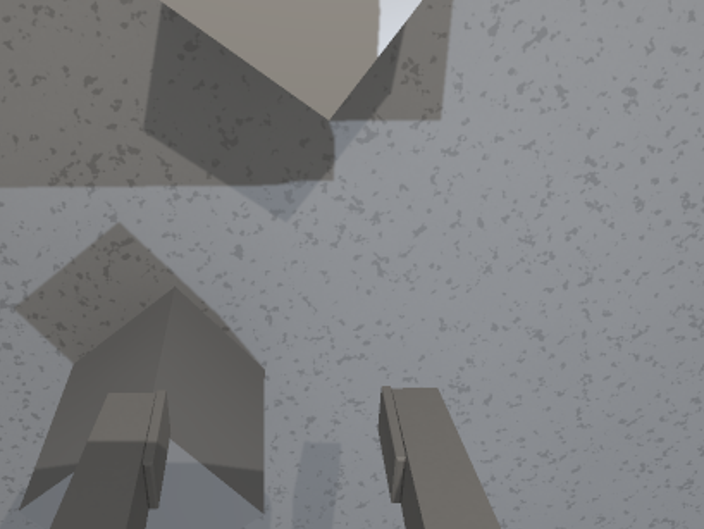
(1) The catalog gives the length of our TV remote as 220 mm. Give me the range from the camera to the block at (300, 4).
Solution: 98 mm
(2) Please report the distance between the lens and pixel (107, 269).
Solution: 149 mm
